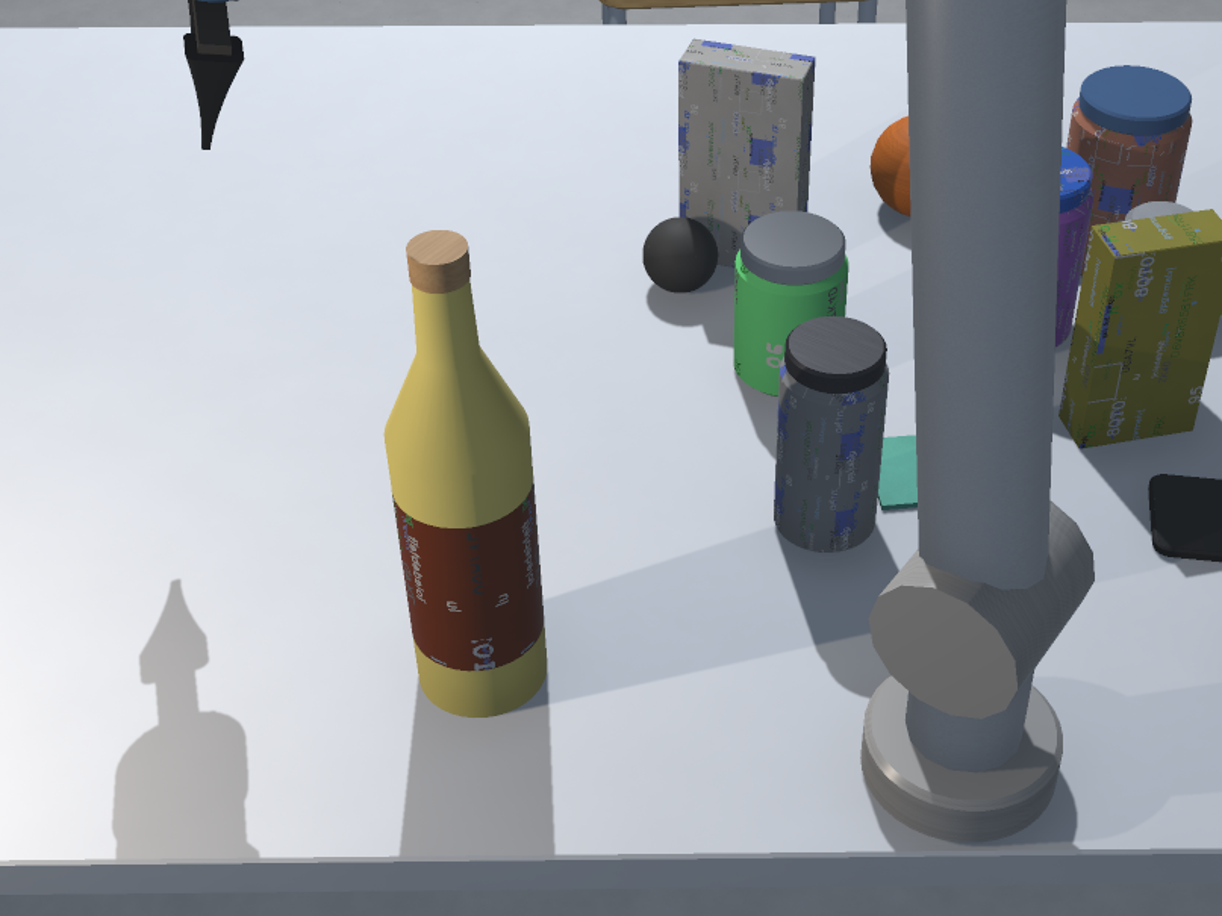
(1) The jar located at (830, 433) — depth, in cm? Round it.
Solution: It's roughly 106 cm from the lens.
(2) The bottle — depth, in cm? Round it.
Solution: Depth: 92 cm.
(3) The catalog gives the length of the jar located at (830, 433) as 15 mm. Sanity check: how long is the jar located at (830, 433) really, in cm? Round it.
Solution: I think there's been a mix-up: it looks like 15 cm, not 15 mm.
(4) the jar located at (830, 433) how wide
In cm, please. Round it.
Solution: Around 6 cm across.
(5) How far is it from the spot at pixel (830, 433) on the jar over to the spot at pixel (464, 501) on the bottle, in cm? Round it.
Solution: My estimate is 25 cm.
